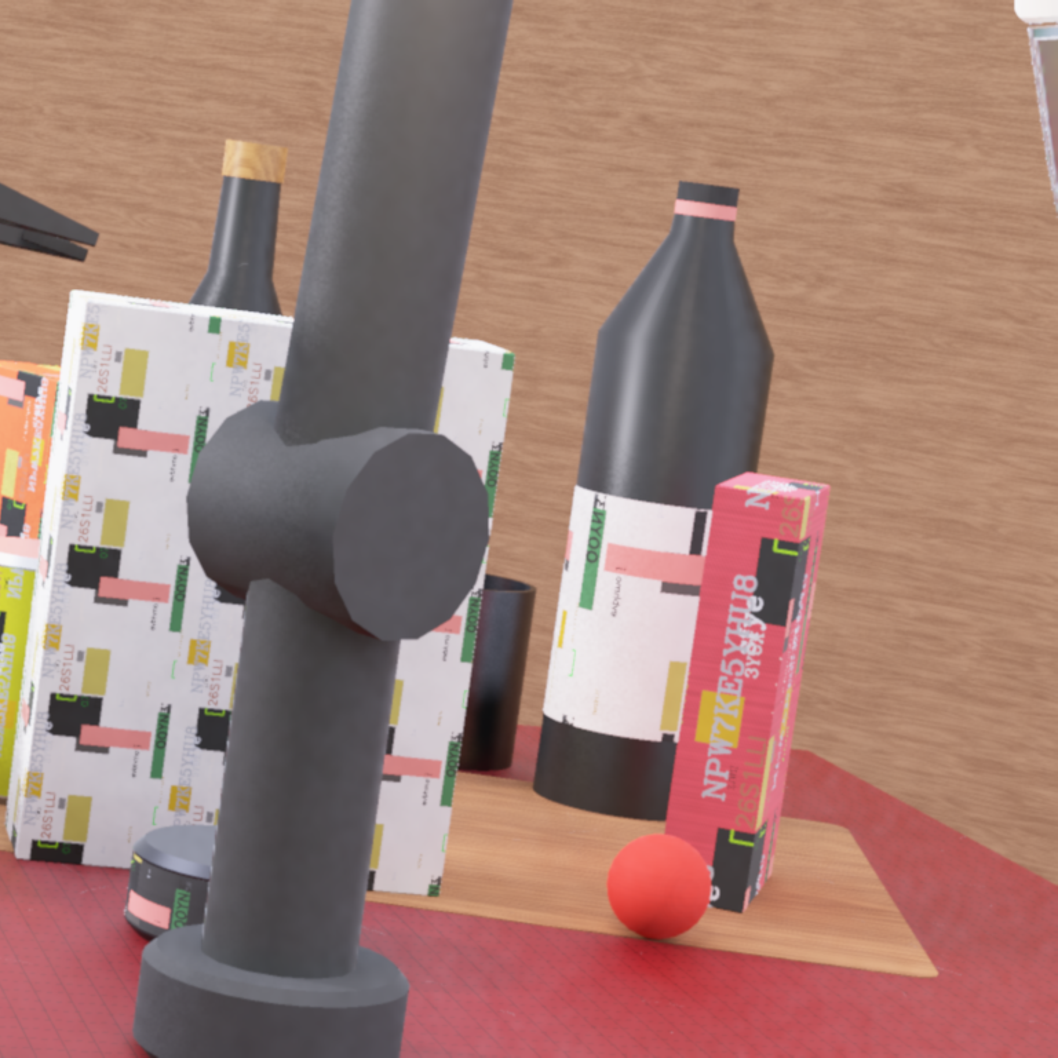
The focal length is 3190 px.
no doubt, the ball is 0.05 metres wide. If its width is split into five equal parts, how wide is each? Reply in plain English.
That would be 0.01 metres.
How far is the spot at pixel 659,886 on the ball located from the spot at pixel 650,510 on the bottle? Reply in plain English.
It comes to 0.35 metres.
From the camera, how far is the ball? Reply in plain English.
Depth: 1.53 metres.
